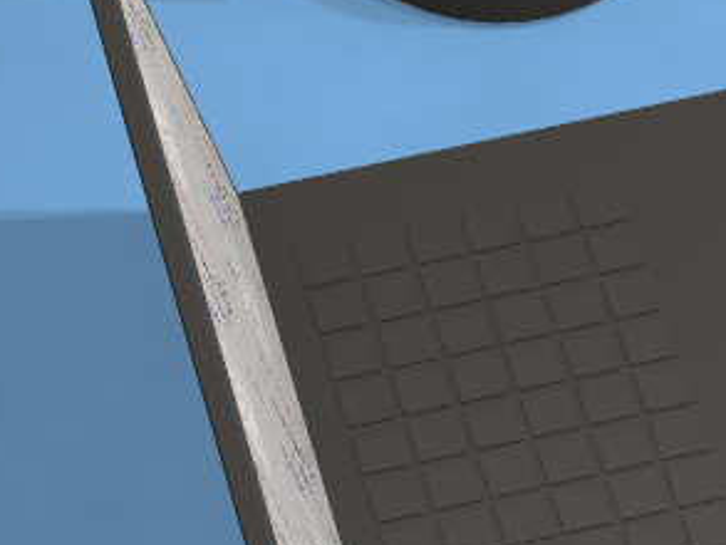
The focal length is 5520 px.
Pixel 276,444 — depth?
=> 1.65 m
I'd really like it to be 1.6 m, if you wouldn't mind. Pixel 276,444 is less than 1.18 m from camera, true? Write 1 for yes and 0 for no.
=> 0
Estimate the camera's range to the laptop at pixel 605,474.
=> 1.78 m
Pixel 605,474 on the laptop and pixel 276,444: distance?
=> 0.17 m
